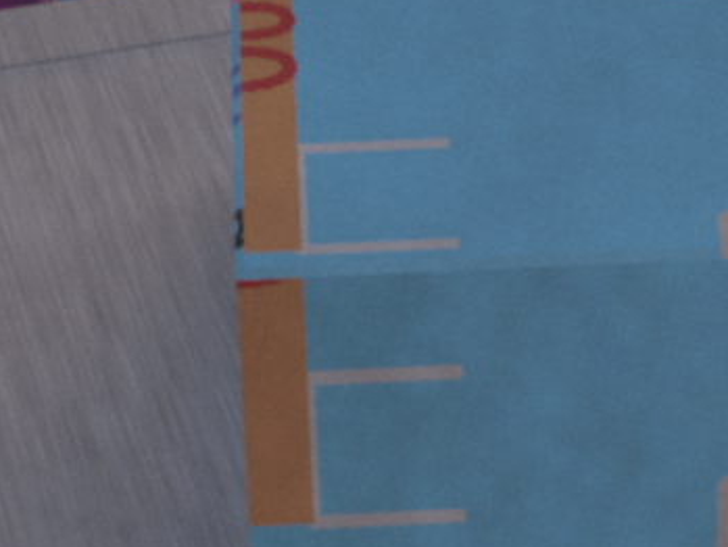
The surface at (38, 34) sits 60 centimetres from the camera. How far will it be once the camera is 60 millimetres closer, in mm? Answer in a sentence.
That would be 540 millimetres.
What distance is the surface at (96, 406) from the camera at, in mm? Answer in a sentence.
The camera is 531 millimetres from the surface at (96, 406).
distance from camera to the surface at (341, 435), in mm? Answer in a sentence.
The camera is 391 millimetres from the surface at (341, 435).
